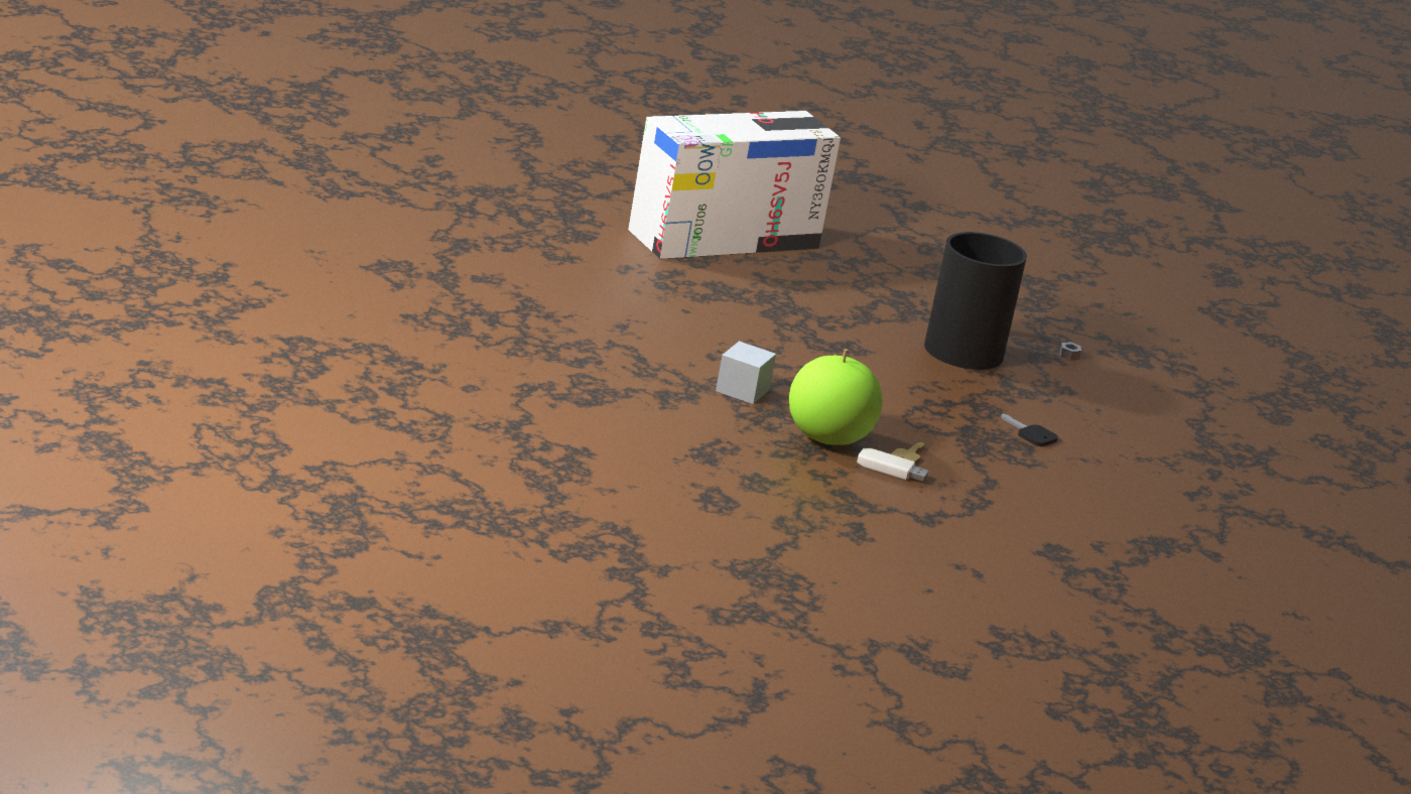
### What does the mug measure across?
About 0.07 m

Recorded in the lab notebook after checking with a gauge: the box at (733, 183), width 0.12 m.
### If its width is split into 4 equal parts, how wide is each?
0.03 m

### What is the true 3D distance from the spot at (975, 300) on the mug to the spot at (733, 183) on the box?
About 0.25 m

